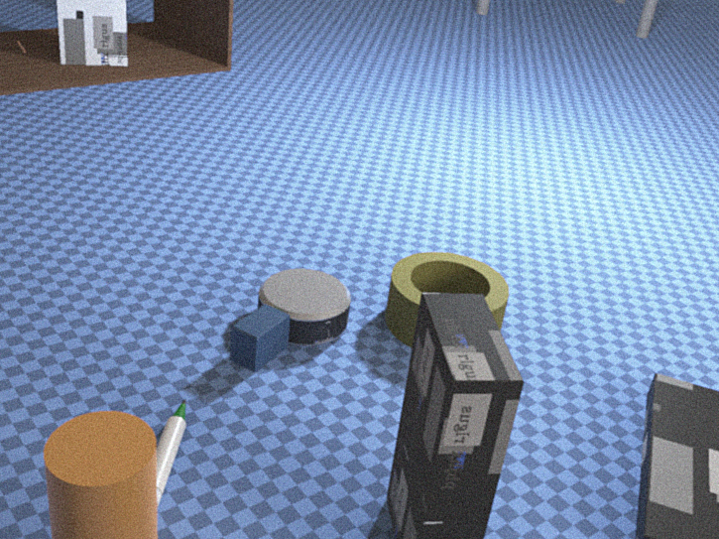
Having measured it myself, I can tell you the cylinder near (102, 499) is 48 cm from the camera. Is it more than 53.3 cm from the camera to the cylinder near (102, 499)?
No.
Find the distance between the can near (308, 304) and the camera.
About 75.4 cm.
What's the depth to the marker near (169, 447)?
About 61.1 cm.
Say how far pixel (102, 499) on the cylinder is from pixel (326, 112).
About 89.3 cm.
